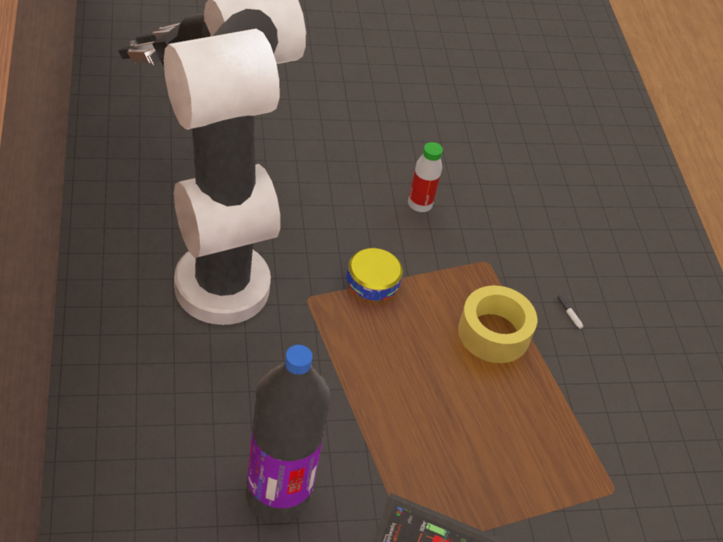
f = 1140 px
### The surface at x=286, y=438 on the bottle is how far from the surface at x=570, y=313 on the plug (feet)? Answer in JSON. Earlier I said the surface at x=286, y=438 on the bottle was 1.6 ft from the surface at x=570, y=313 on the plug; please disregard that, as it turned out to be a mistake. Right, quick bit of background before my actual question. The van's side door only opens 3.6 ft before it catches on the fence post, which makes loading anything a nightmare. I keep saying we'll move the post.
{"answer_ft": 2.1}

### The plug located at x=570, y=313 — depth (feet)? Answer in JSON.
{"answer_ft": 5.9}

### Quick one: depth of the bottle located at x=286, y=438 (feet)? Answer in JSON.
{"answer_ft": 4.4}

